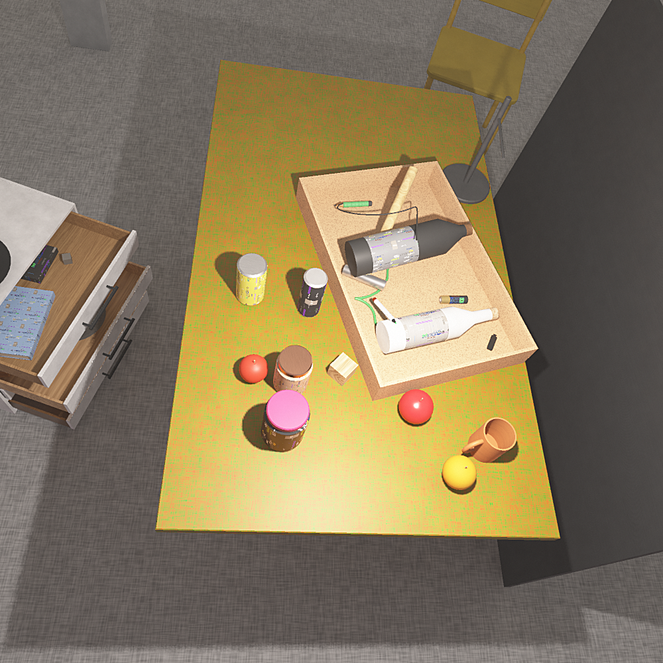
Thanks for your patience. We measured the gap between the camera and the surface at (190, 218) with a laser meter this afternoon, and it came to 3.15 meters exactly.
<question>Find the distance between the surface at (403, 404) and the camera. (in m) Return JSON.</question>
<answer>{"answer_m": 1.51}</answer>
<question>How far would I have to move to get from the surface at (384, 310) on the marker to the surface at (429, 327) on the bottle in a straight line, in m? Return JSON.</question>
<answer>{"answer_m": 0.14}</answer>
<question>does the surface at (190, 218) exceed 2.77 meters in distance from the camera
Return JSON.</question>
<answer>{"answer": true}</answer>
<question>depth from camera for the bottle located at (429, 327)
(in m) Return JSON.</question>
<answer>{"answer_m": 1.6}</answer>
